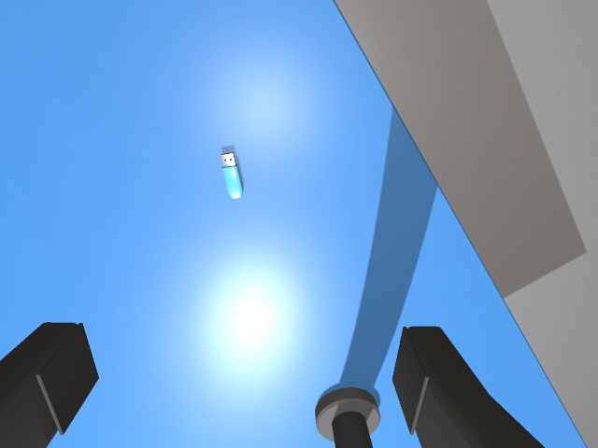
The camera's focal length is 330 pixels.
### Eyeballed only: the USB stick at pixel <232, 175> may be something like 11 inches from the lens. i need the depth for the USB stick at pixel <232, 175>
Roughly 12.5 inches.

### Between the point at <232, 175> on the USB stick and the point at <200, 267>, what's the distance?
Roughly 4.5 inches.

